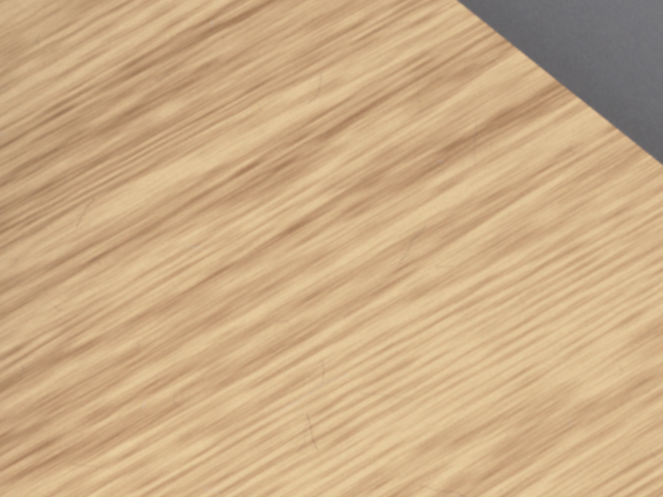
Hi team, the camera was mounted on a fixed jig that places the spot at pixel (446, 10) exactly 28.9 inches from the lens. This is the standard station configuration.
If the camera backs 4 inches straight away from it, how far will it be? Going by the figure you gave, it's 32.9 inches.
